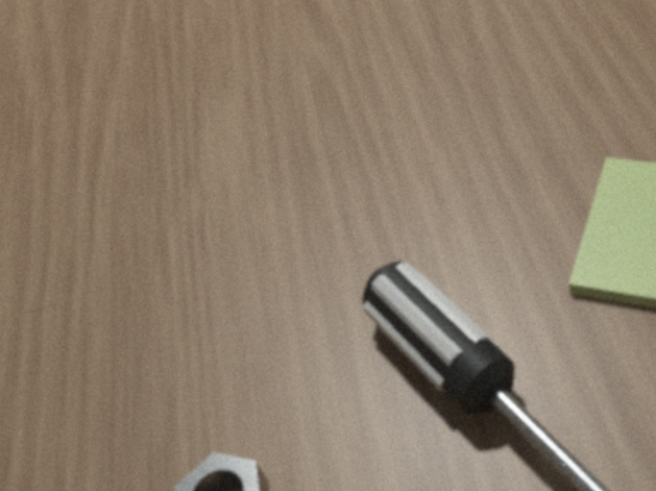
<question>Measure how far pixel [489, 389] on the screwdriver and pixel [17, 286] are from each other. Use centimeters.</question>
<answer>15.6 centimetres</answer>
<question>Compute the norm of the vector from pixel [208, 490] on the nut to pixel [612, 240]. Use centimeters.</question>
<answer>12 centimetres</answer>
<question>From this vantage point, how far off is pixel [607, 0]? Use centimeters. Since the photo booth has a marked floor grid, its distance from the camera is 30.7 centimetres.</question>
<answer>30.7 centimetres</answer>
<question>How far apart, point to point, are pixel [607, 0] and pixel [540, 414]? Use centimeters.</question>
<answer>16.7 centimetres</answer>
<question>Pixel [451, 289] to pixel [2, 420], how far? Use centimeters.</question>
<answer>12.5 centimetres</answer>
